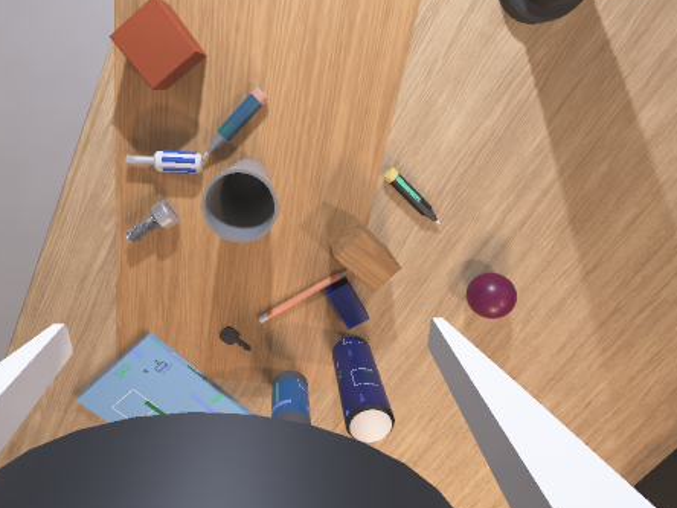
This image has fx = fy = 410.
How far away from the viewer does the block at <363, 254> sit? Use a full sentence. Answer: The range from the camera to the block at <363, 254> is 44.9 cm.
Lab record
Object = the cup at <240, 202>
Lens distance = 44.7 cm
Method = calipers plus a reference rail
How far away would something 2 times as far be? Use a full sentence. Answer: That would be 89.4 cm.
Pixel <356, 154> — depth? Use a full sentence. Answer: The z-distance from the camera to pixel <356, 154> is 46.7 cm.
